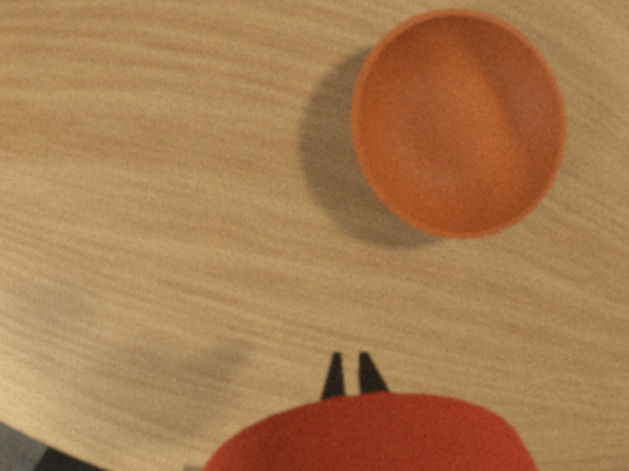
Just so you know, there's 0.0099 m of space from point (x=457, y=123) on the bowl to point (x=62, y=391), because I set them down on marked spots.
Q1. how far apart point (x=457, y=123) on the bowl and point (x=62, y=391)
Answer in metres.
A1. Roughly 0.309 m. The 0.0099 m figure must have the wrong number or unit.

